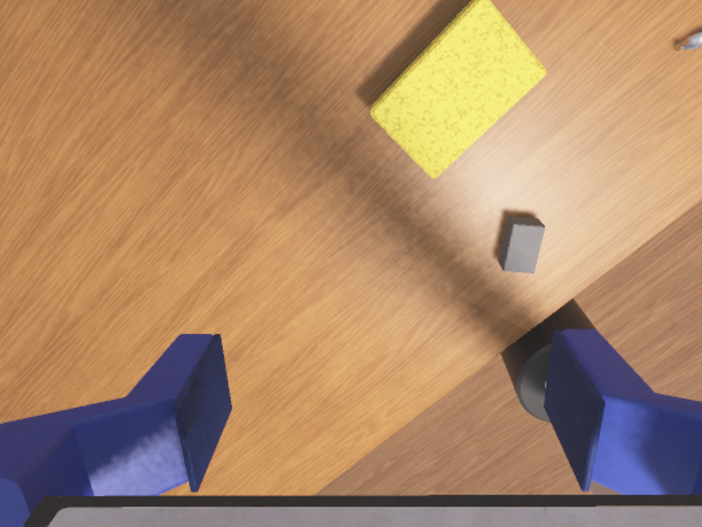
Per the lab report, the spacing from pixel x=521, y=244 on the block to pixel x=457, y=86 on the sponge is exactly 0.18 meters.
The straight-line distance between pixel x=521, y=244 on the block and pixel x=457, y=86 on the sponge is 0.18 meters.
